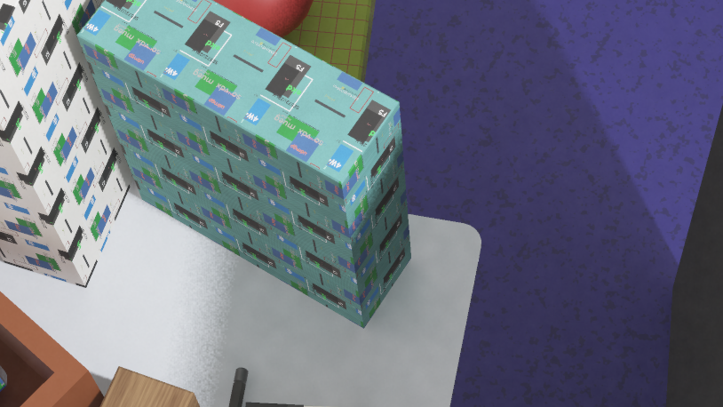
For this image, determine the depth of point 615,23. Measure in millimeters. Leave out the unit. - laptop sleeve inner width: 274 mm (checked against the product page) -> 2046
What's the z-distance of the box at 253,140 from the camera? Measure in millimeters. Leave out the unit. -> 974
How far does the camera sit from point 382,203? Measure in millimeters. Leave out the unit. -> 1040
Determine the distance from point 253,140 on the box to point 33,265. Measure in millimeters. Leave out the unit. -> 251
